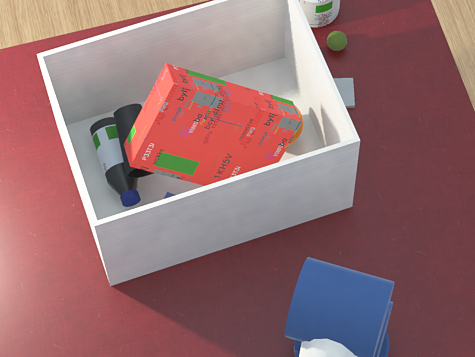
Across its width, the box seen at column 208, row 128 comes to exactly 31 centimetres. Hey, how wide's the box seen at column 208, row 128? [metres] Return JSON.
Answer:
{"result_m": 0.31}
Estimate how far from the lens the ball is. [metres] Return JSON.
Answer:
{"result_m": 3.09}
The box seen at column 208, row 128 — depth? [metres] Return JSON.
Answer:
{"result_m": 2.78}
